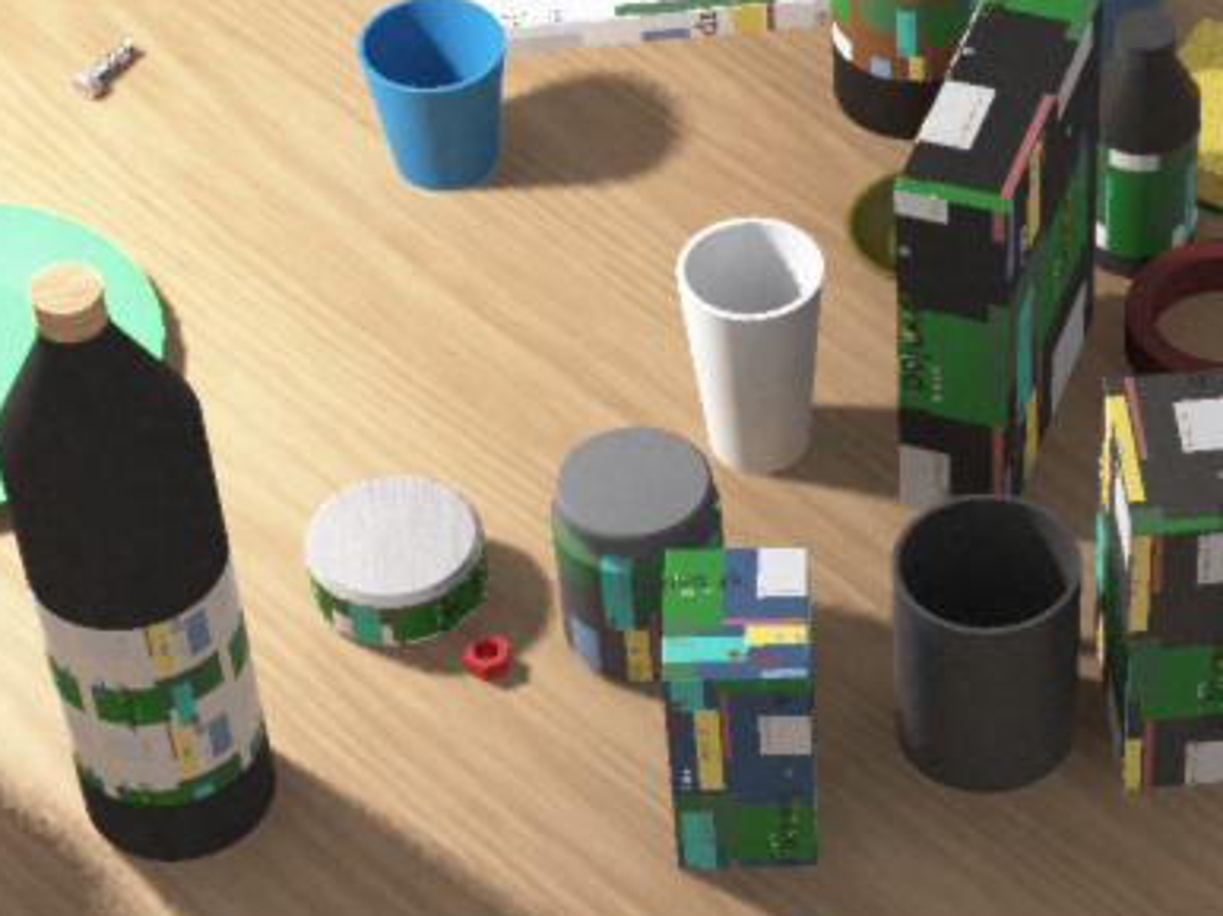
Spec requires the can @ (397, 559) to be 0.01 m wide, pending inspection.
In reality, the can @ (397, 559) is 0.08 m wide.
